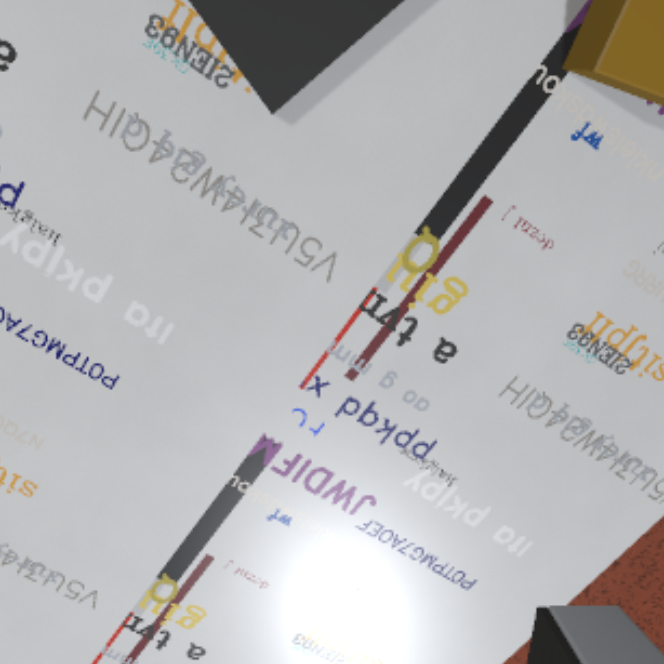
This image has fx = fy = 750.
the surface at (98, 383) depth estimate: 9.9 in.
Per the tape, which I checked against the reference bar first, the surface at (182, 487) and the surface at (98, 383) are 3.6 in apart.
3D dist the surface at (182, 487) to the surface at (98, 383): 3.6 in.
